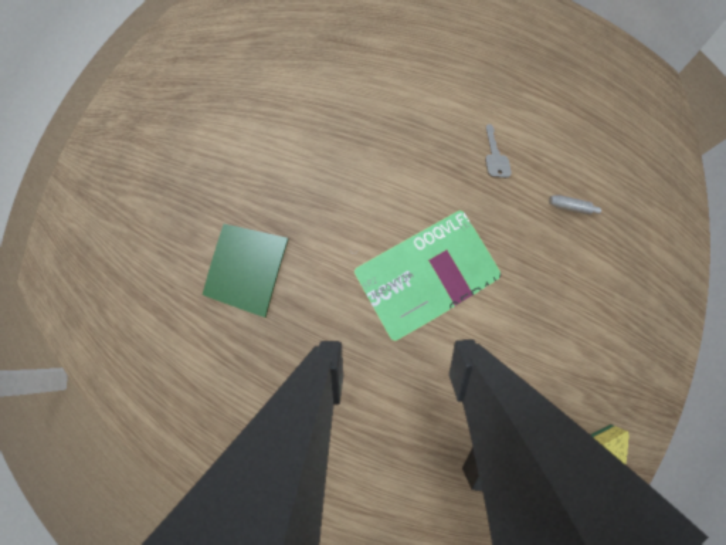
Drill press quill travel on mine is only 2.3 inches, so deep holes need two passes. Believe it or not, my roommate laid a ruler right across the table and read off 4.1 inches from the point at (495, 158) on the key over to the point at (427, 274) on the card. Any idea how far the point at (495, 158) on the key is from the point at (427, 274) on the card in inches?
Straight line: 4.1 inches.

